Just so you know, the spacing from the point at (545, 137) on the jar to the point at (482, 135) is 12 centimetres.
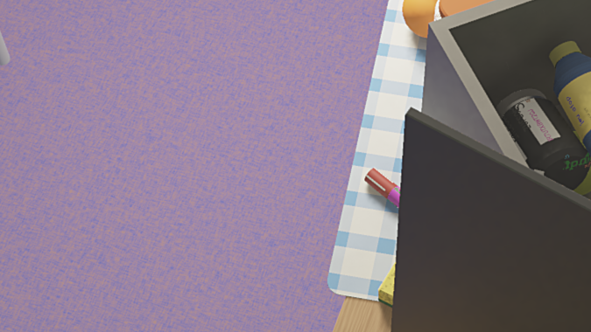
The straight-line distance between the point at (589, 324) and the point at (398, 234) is 20.1 centimetres.
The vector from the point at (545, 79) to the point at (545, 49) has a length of 6.9 centimetres.
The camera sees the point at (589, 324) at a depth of 116.3 centimetres.
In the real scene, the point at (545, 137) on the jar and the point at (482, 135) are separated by 12 centimetres, point to point.
